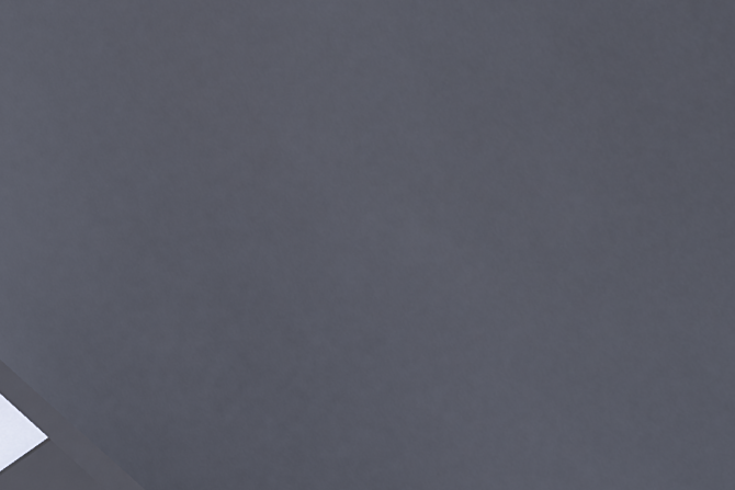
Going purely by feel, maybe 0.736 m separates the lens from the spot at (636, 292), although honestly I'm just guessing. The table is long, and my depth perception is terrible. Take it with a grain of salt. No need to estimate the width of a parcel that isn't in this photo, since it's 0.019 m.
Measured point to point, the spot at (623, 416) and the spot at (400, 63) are 0.058 m apart.
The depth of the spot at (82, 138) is 0.457 m.
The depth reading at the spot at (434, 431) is 0.426 m.
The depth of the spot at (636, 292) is 0.374 m.
